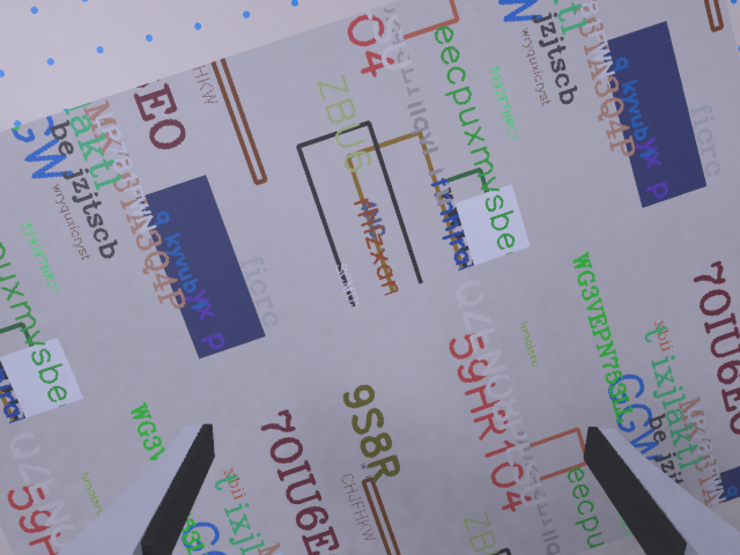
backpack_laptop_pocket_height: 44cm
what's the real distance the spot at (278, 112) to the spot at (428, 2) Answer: 6.1cm
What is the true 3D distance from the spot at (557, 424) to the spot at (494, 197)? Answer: 8.7cm
